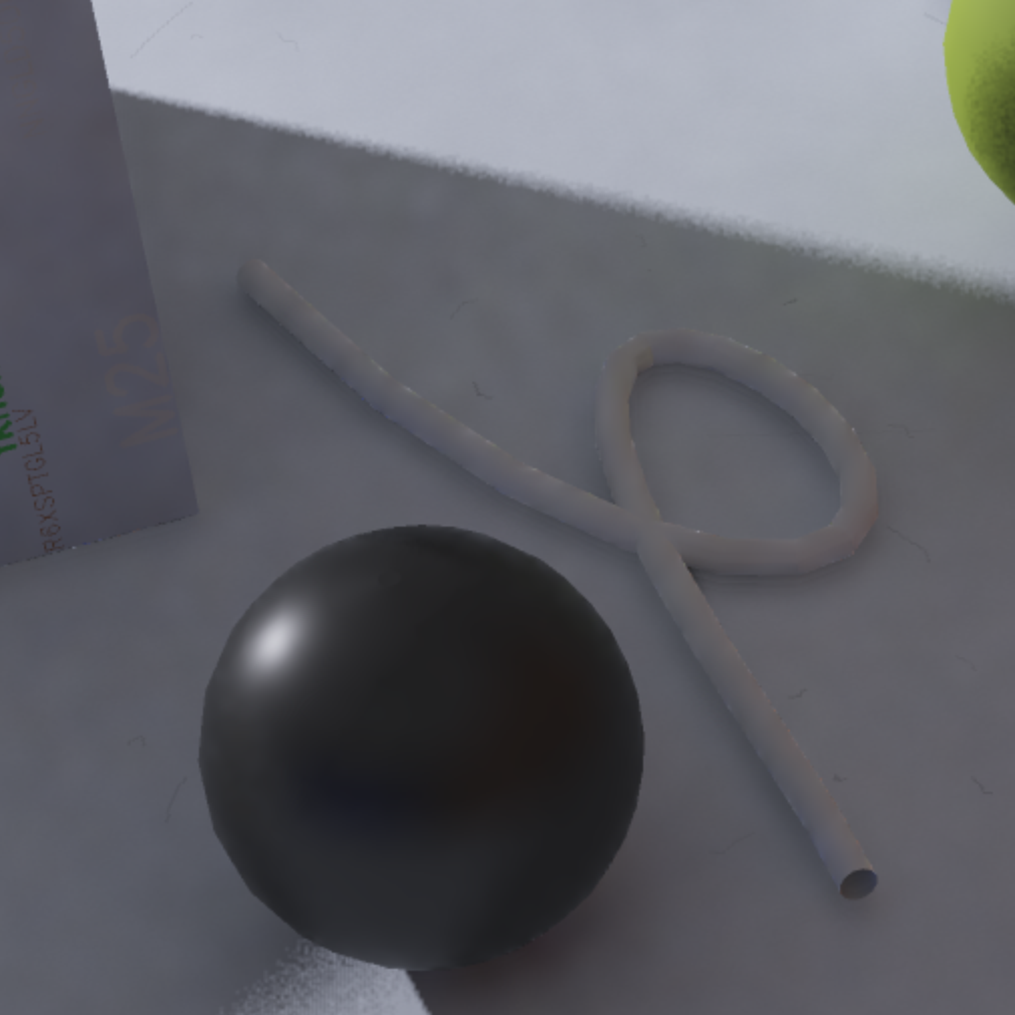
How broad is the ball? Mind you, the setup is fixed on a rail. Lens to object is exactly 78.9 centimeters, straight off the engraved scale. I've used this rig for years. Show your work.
Distance: about 78.9 cm (from the question)
Edges: (199, 747), (642, 747)
Span in the image = 642 - 199 = 443 px
Focal length: about 5940 px
Physical span = distance * span in the image / focal length = 78.9 * 443 / 5940 = 5.9 cm
